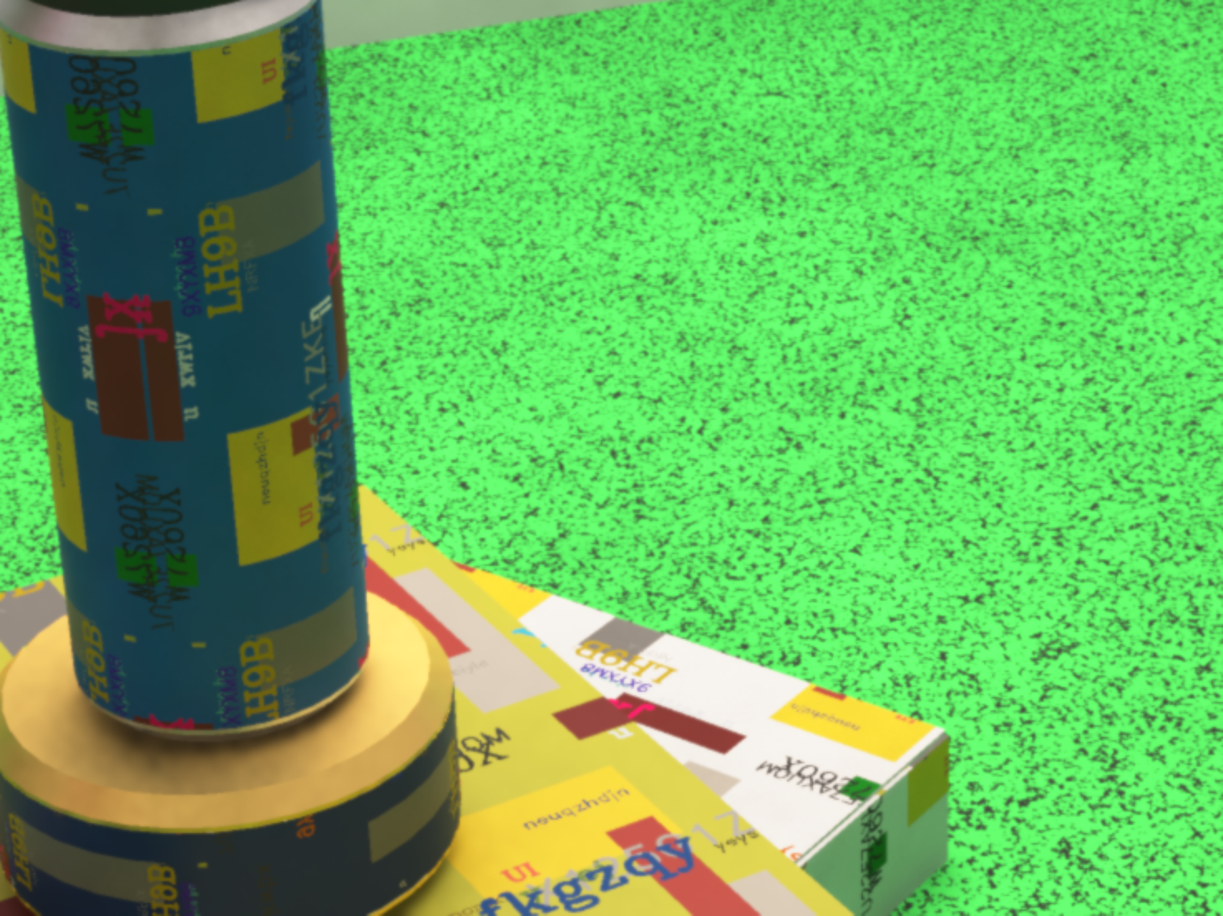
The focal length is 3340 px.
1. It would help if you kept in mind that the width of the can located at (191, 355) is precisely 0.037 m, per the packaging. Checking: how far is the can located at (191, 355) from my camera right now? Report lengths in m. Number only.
0.393
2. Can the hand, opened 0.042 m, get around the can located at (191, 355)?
yes
